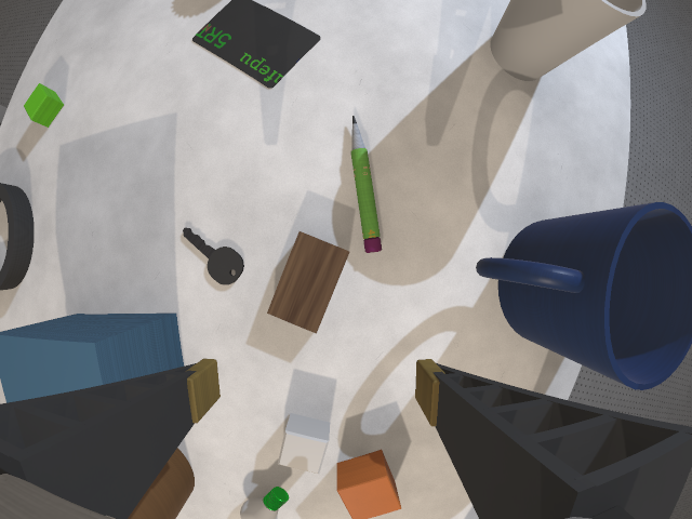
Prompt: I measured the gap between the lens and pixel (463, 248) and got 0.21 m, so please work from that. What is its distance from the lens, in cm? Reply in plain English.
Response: The stated value is 21 cm.

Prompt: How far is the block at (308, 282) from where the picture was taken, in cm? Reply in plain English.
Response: The camera is 19.1 cm from the block at (308, 282).

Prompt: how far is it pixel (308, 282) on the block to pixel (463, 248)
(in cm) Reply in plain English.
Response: Straight line: 10 cm.

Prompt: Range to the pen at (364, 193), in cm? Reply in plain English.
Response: 19.8 cm.

